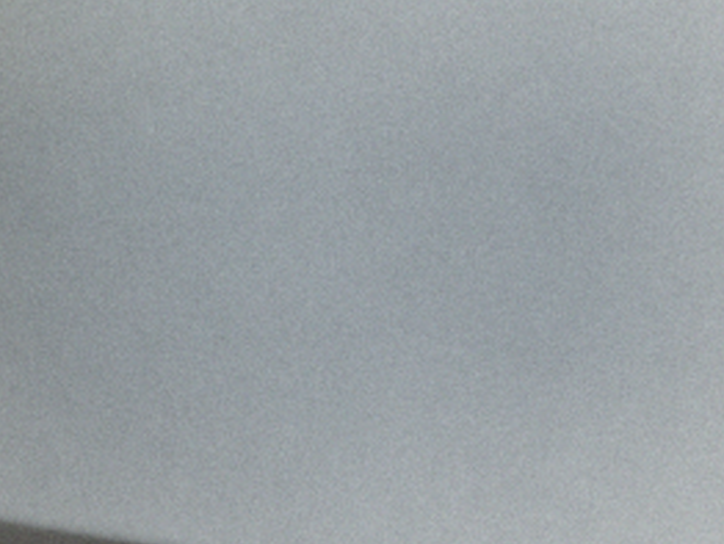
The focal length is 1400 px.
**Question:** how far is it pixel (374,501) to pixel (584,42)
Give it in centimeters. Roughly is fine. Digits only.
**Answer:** 3

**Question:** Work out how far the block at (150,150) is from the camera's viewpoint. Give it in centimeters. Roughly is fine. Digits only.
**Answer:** 9

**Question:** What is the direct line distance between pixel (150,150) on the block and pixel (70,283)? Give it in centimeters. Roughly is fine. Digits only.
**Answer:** 1

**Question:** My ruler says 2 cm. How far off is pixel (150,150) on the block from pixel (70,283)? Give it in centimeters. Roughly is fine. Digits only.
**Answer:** 2

